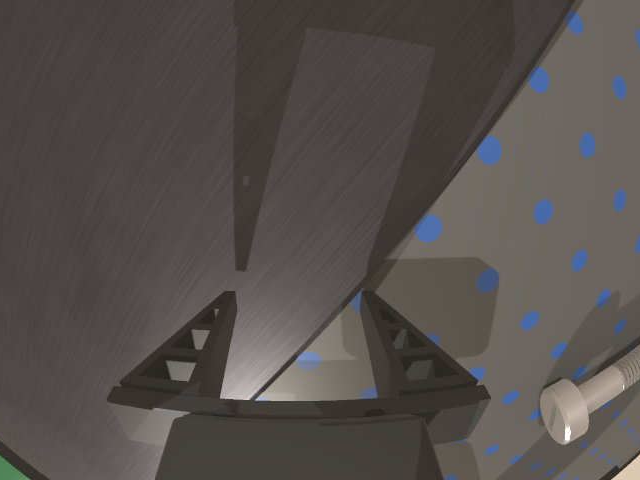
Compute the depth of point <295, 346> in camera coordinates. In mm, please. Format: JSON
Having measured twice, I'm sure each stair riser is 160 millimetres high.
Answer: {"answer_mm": 144}
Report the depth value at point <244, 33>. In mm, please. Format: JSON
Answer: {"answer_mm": 101}
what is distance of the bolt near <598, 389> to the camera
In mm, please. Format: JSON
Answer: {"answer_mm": 132}
